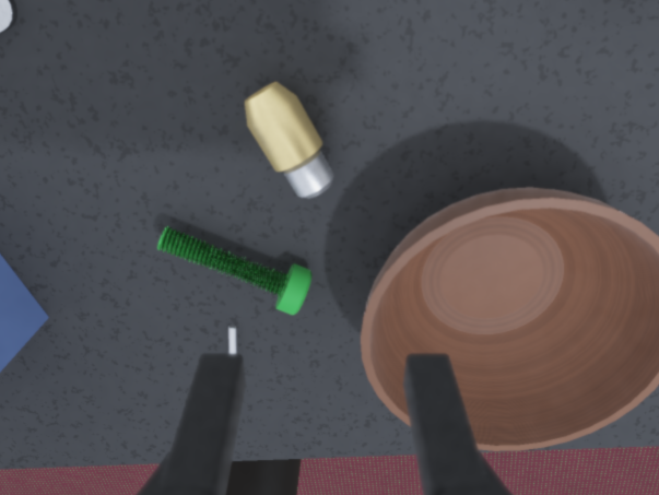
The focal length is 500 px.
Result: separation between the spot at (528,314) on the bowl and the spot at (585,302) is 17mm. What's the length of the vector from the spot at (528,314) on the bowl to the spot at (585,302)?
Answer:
17mm.
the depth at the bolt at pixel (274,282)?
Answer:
About 151mm.
